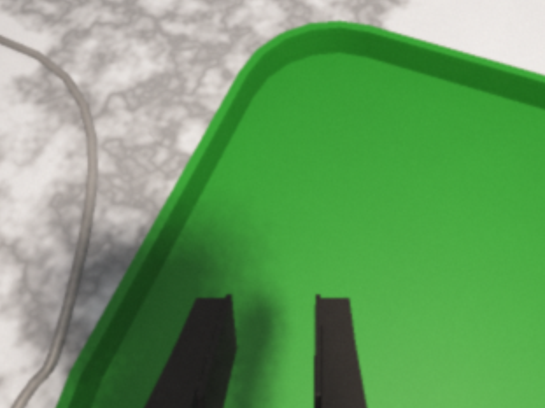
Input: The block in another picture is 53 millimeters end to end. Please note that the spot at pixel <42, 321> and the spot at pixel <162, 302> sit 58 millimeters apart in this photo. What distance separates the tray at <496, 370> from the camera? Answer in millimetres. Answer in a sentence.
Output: Relative to the camera, the tray at <496, 370> sits at a depth of 204 millimeters.
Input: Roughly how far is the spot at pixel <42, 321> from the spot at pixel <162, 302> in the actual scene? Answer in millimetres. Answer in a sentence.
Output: The direct distance between the spot at pixel <42, 321> and the spot at pixel <162, 302> works out to 58 millimeters.
